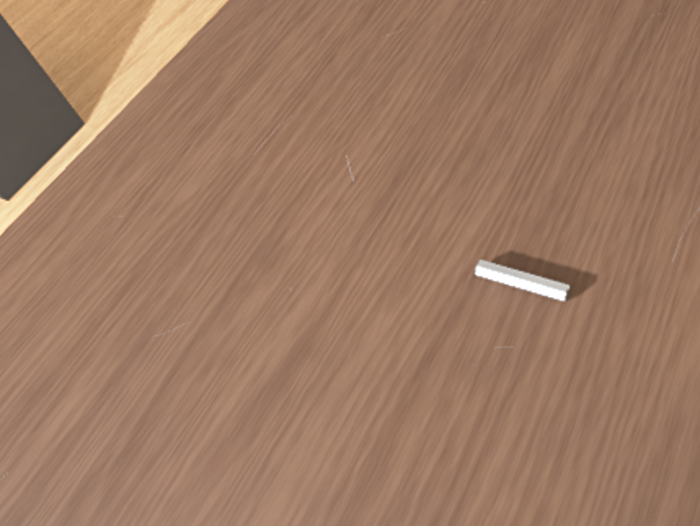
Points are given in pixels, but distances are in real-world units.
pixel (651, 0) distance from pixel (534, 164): 104 millimeters
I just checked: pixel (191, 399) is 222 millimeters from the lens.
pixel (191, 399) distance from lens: 222 millimeters
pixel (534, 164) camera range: 241 millimeters
